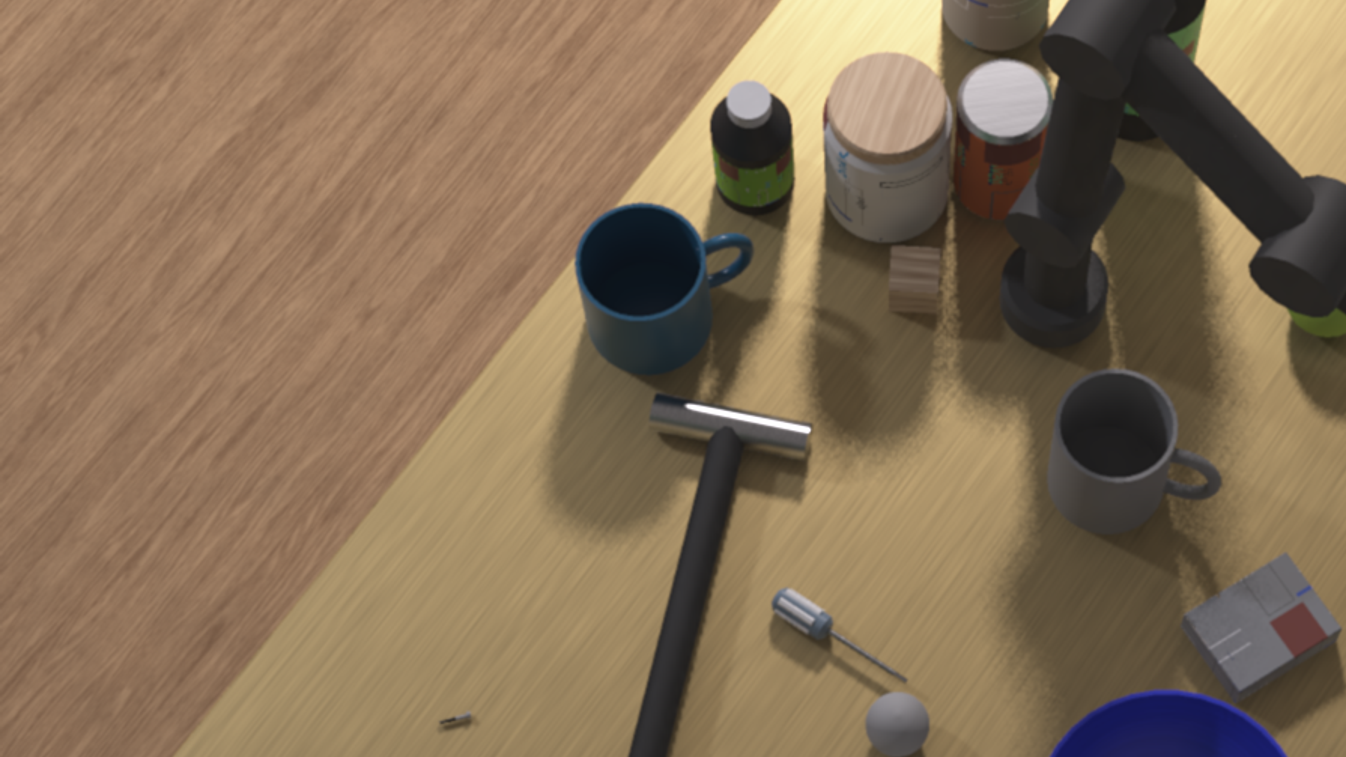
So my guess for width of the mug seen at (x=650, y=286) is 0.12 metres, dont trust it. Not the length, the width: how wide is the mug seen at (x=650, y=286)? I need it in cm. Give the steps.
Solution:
Distance ≈ 205.4 cm
Edge pixels: (579, 244), (711, 319)
Size in the image = √((711 - 579)² + (319 - 244)²) = 152 px
Focal length ≈ 2990 px
Physical size = distance · size in the image / focal length = 205.4 · 152 / 2990 = 10.4 cm
